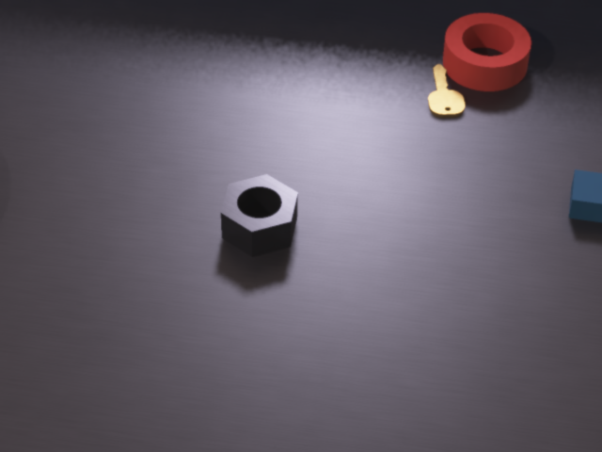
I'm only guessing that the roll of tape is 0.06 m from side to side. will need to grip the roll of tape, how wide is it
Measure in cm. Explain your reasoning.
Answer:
Depth ~ 89.1 cm
Endpoints: (444, 46), (527, 58)
Span in the image = sqrt((527 - 444)**2 + (58 - 46)**2) = 84 px
Focal length ~ 1470 px
Real span = depth * span in the image / focal length = 89.1 * 84 / 1470 = 5.1 cm
